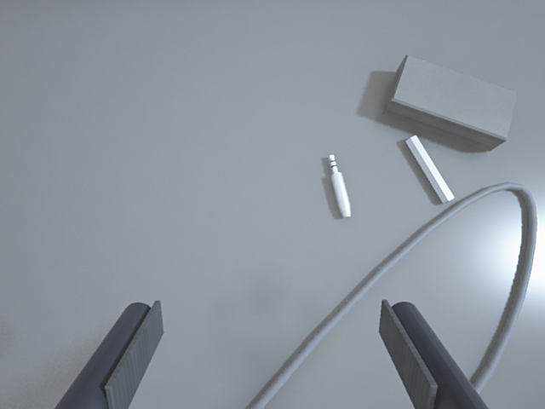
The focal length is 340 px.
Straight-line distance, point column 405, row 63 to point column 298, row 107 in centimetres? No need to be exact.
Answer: 8
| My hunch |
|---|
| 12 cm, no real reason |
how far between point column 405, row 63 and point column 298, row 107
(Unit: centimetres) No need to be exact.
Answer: 8
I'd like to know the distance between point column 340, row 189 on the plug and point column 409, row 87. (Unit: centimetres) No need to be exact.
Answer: 8
